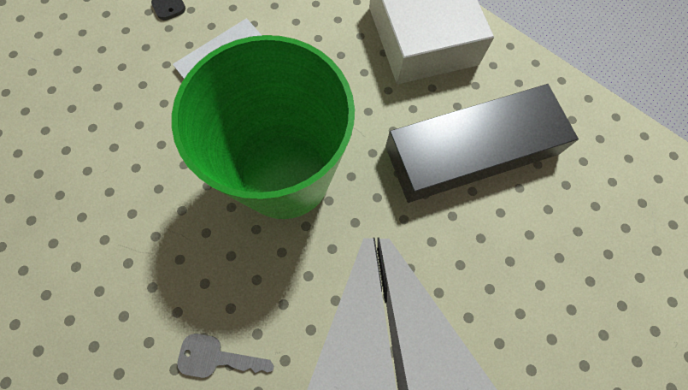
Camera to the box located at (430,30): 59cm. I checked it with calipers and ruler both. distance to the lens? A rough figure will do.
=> 59cm
